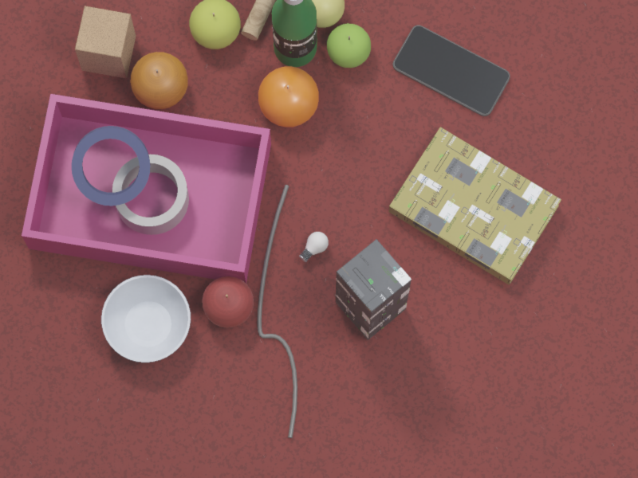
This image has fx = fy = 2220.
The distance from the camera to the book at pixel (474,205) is 3 m.
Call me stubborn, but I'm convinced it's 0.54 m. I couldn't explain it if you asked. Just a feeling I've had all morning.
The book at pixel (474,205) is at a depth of 3 m.
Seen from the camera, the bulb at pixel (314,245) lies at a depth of 2.99 m.
